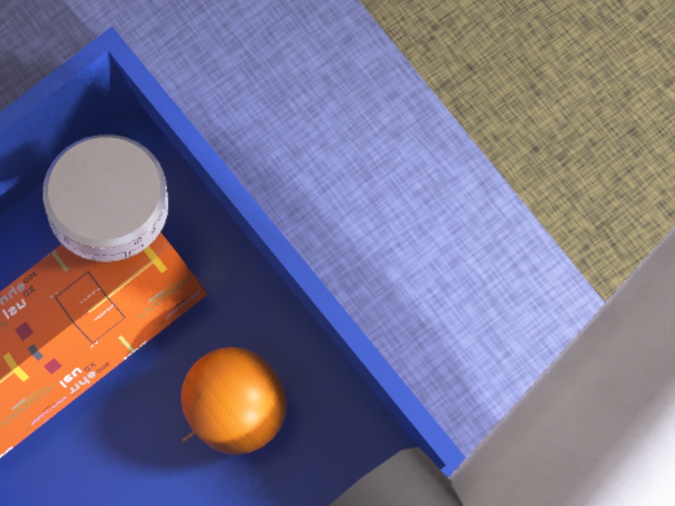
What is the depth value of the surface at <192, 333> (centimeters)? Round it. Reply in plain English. The surface at <192, 333> is at a depth of 121 cm.
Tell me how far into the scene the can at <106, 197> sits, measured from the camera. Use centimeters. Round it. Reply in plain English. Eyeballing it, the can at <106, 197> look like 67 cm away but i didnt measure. The range from the camera to the can at <106, 197> is 112 cm.
